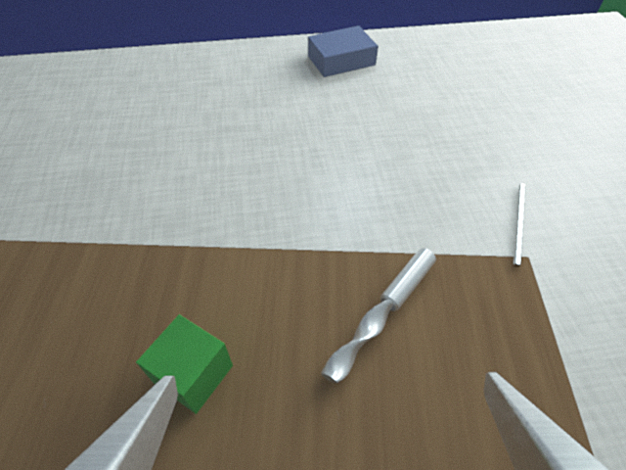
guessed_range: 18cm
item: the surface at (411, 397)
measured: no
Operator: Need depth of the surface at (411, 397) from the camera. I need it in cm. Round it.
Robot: 23cm
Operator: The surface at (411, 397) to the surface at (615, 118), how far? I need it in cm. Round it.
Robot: 32cm
